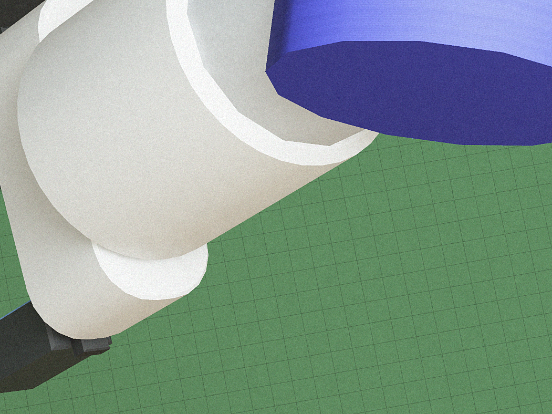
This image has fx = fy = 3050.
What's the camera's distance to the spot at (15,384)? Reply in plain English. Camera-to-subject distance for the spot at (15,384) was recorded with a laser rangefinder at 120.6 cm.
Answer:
The depth is 120.6 cm.
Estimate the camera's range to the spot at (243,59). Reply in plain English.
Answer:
The depth is 101.2 cm.
